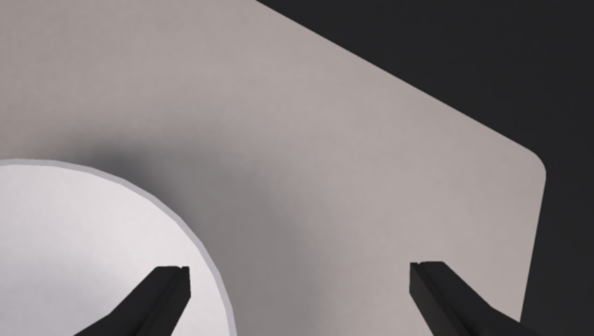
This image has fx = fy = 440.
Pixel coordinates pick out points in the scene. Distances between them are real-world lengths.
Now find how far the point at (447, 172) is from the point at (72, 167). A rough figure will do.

22 centimetres.

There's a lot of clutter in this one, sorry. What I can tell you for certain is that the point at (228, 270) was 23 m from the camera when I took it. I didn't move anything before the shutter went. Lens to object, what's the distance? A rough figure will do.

I think there's been a mix-up: it looks like 23 centimetres, not 23 m.

